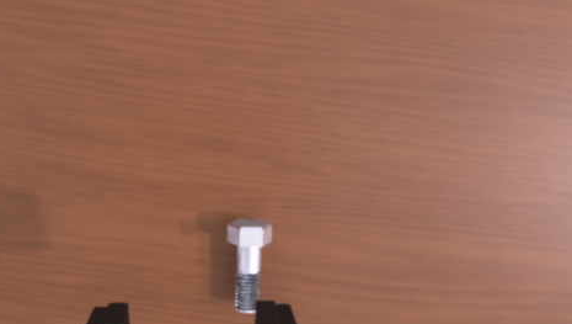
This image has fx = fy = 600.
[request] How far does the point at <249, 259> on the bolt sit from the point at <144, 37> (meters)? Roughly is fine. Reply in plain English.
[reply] From the point at <249, 259> on the bolt to the point at <144, 37> it is 0.1 m.
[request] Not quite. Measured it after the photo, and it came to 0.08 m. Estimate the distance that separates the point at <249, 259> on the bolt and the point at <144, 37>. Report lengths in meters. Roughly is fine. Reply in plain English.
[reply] Going straight from the point at <249, 259> on the bolt to the point at <144, 37> covers 0.08 m.
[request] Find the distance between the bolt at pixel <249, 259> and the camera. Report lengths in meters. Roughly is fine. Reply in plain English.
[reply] In camera coordinates, the bolt at pixel <249, 259> has a depth of 0.2 m.
